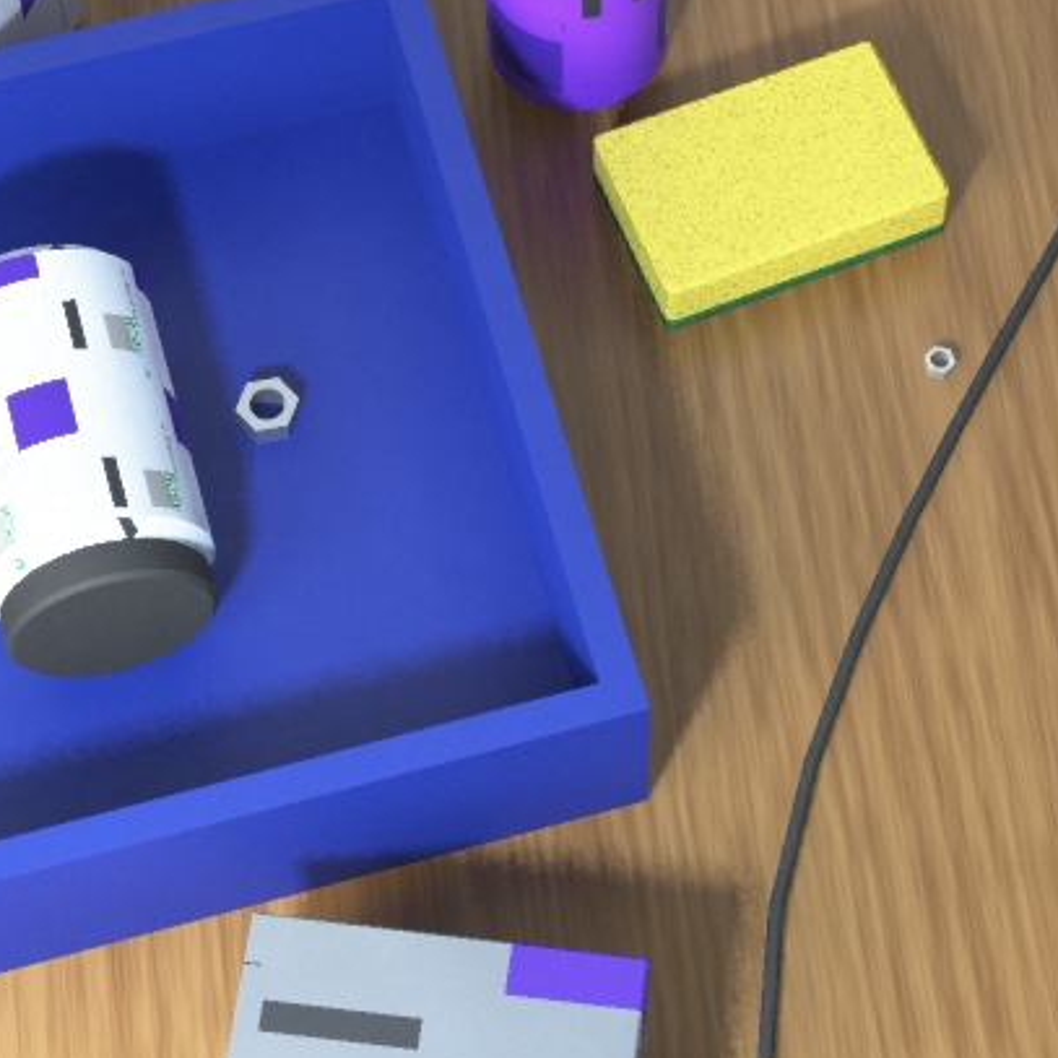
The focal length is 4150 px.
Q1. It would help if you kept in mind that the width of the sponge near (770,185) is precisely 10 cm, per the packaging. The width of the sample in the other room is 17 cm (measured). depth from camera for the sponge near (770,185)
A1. About 194 cm.

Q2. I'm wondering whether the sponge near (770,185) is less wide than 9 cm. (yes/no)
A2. No.

